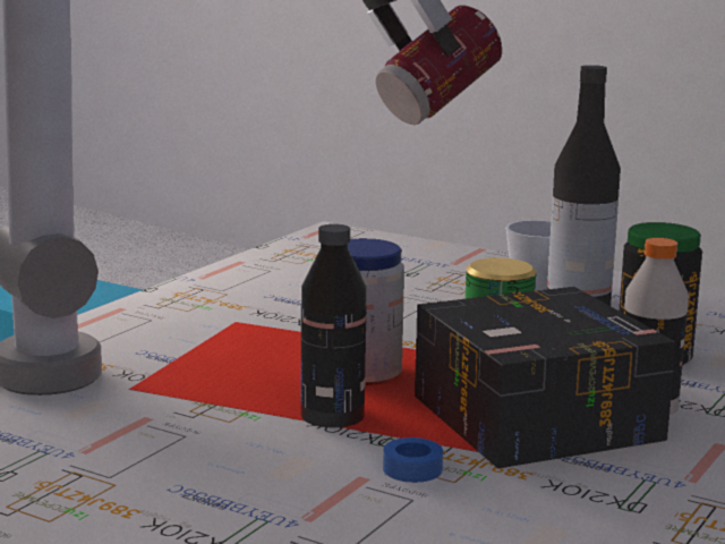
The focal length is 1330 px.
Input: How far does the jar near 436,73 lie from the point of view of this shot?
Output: Roughly 1505mm.
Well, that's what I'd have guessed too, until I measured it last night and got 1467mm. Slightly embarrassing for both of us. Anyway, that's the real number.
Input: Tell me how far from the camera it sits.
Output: It's 1467mm.
